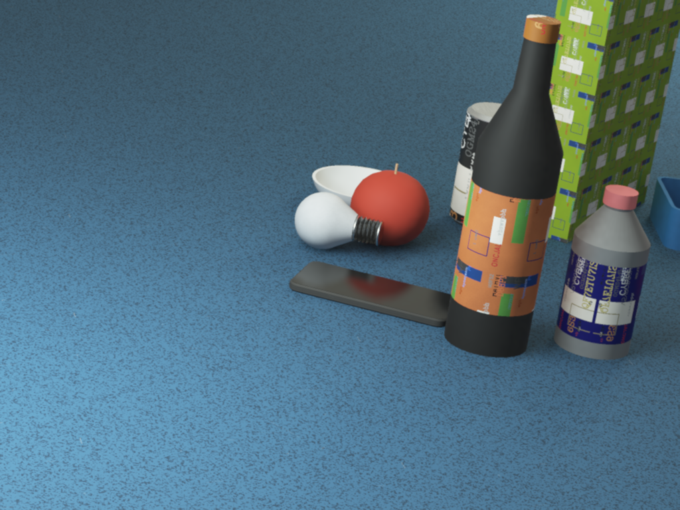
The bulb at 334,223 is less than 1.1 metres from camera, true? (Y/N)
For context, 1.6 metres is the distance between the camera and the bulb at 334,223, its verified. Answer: N.
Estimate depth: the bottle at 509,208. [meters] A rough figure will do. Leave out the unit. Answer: 1.4
